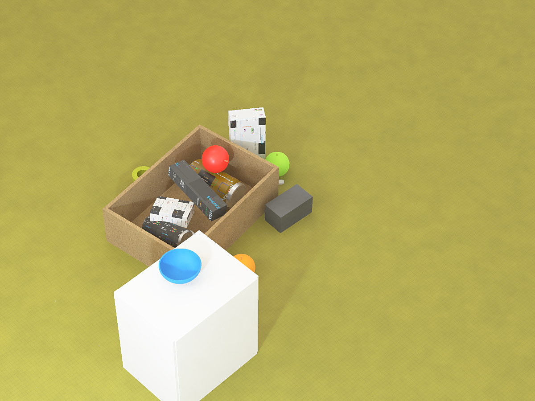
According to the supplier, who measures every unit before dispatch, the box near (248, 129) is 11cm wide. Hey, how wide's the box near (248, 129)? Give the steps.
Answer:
True span = 11.0 cm (as stated)
There's nothing to calculate: the width is 11.0 cm.
